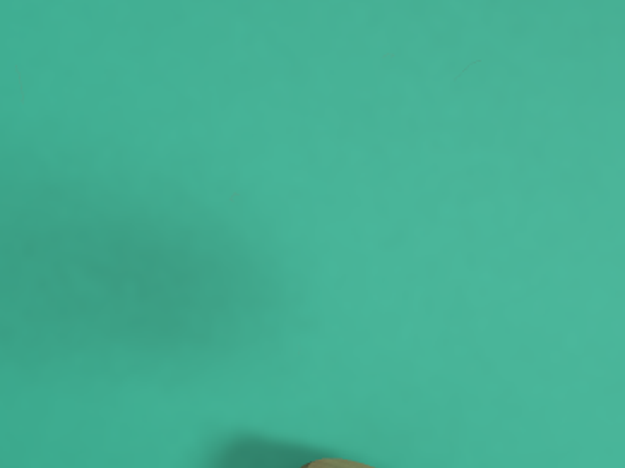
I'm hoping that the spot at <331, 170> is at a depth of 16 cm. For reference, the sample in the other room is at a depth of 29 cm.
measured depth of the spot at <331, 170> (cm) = 20
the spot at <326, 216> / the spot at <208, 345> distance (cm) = 4
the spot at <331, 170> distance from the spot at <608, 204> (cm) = 7
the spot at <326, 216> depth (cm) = 21
